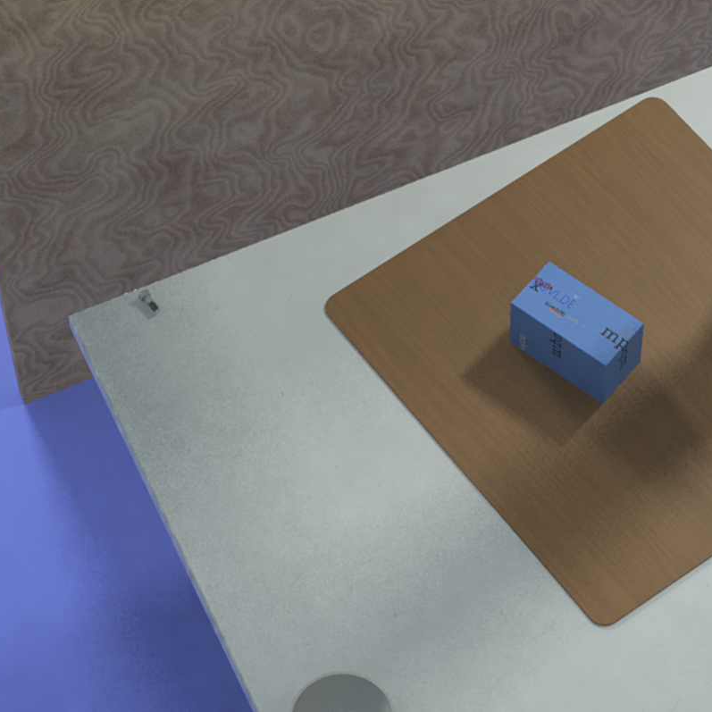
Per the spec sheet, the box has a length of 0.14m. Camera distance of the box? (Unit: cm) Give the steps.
Physical size = 14.0 cm (from the question)
Edges: (519, 294), (632, 369)
Apparent size = √((632 - 519)² + (369 - 294)²) = 136 px
Focal length ≈ 3330 px
Distance from the camera = focal length · physical size / apparent size = 3330 · 14.0 / 136 = 342.8 cm
